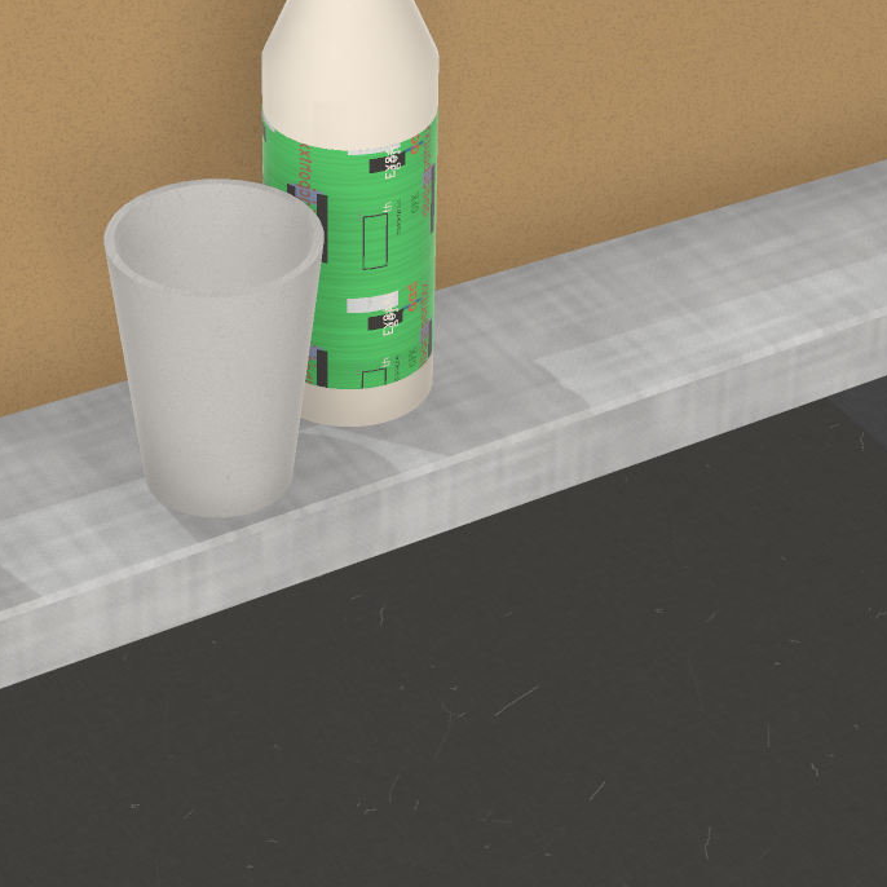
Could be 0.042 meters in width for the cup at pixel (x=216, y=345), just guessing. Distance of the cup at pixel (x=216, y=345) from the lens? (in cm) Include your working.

Actual span ≈ 5.8 cm
Endpoints: (126, 363), (311, 331)
Span in pixels = √((311 − 126)² + (363 − 331)²) = 188 px
Focal length ≈ 3810 px
Depth = focal length × actual span / span in pixels = 3810 × 5.8 / 188 = 117.5 cm
